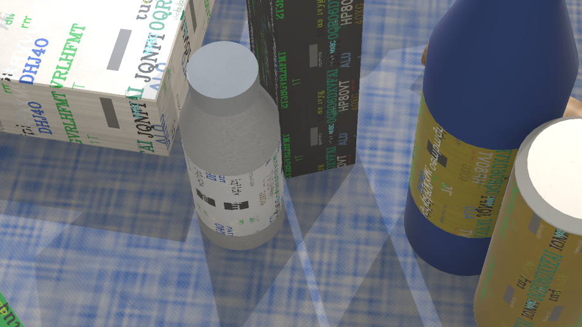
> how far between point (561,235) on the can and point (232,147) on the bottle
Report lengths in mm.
146
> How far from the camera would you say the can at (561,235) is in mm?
381
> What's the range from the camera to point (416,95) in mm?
571
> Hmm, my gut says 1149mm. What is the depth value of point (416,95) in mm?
571
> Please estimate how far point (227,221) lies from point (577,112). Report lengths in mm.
189
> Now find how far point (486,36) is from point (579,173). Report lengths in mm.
62
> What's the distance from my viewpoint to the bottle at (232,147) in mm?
447
